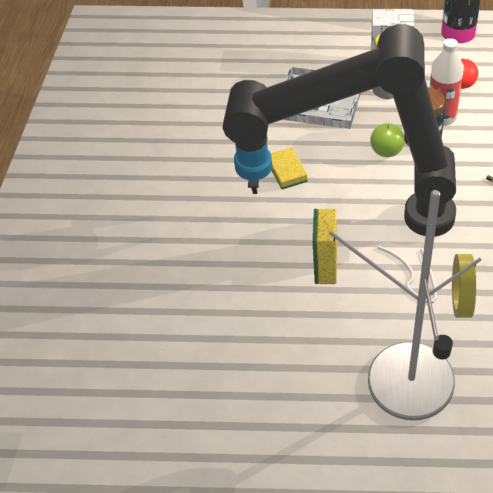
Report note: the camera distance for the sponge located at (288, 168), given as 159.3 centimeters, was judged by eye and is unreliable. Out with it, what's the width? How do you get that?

Distance ≈ 169.4 cm
Edges: (274, 174), (300, 161)
Apparent size = √((300 - 274)² + (174 - 161)²) = 29 px
Focal length ≈ 790 px
Actual size = distance × apparent size / focal length = 169.4 × 29 / 790 = 6.2 cm
